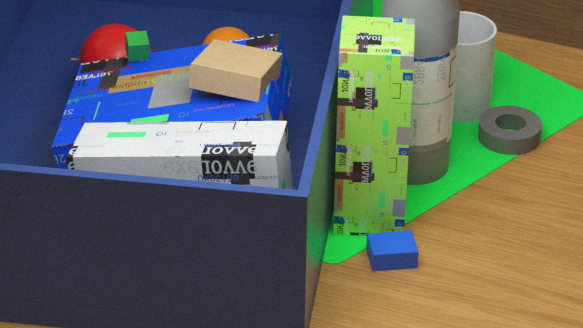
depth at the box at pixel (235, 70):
1.95 metres
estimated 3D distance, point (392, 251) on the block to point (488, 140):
0.23 metres
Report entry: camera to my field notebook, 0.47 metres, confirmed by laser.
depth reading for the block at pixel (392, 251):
1.94 metres
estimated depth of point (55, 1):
2.36 metres
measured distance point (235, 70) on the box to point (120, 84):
0.15 metres
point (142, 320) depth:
1.85 metres
